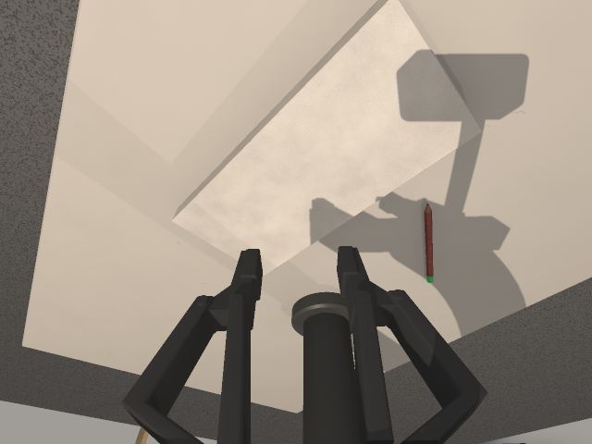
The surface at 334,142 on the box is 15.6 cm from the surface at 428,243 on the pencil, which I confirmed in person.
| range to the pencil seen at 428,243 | 30.5 cm |
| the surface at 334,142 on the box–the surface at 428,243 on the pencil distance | 15.6 cm |
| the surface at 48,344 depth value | 47.8 cm |
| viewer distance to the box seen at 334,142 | 21.9 cm |
